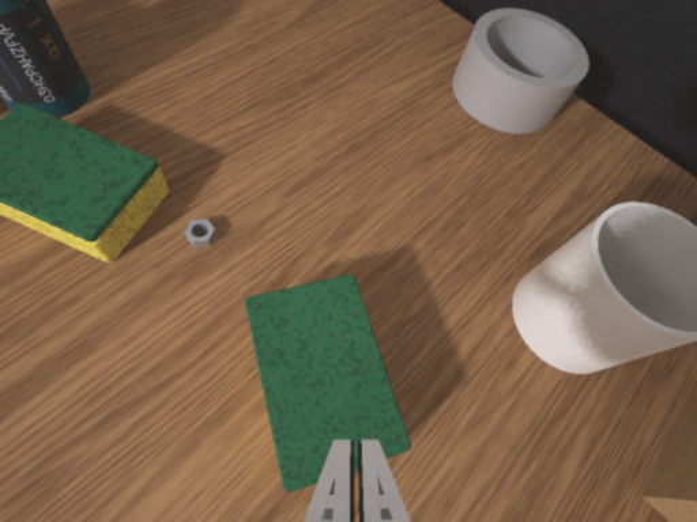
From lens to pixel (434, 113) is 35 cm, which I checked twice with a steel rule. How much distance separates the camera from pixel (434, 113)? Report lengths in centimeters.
35 centimetres
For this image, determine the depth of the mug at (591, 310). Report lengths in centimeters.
approximately 20.8 centimetres
